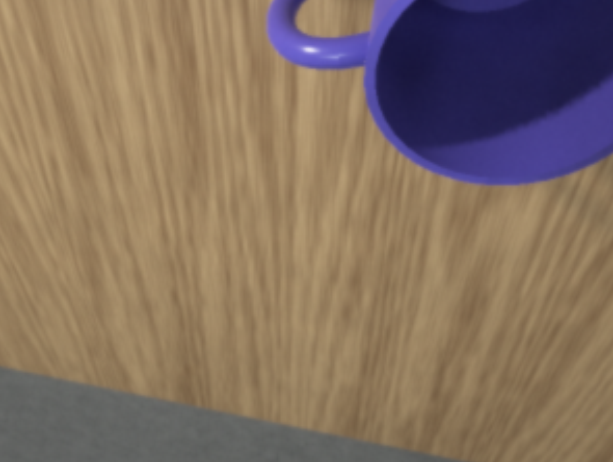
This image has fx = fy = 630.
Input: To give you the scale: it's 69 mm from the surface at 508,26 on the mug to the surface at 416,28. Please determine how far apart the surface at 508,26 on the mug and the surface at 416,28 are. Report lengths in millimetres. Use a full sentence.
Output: Going straight from the surface at 508,26 on the mug to the surface at 416,28 covers 69 mm.
